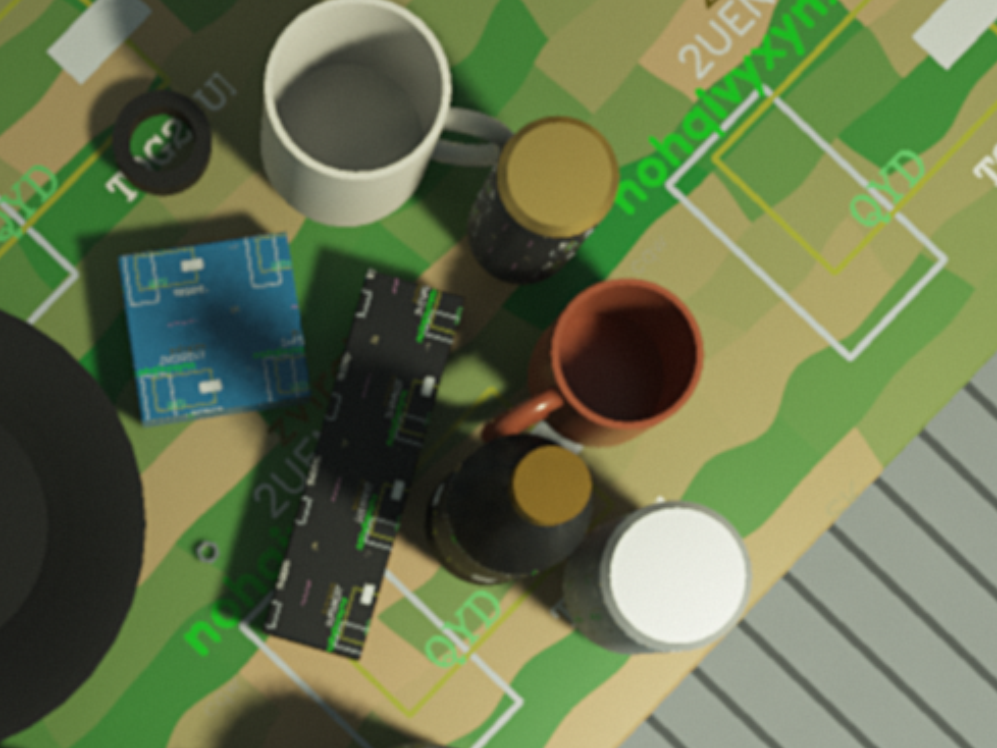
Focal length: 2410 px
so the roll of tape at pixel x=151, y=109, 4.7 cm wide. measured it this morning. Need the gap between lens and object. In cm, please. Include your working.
Actual size = 4.7 cm, as given
Edges: (113, 142), (211, 142)
Apparent size = 211 - 113 = 98 px
Distance from the camera = focal length * actual size / apparent size = 2410 * 4.7 / 98 = 115.6 cm
